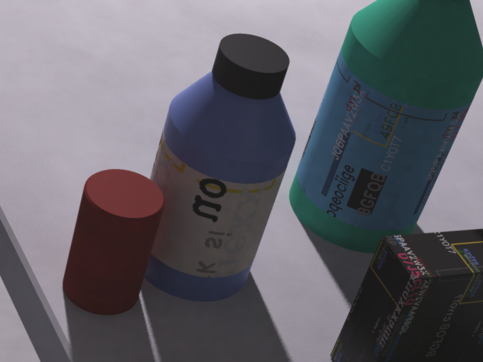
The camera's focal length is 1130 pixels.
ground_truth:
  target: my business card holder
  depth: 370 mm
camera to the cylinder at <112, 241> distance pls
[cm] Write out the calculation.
Actual span ≈ 6.3 cm
Opposite edges: (94, 313), (130, 171)
Span in the image = √((130 − 94)² + (313 − 171)²) = 146 px
Distance = focal length × actual span / span in the image = 1130 × 6.3 / 146 = 48.8 cm
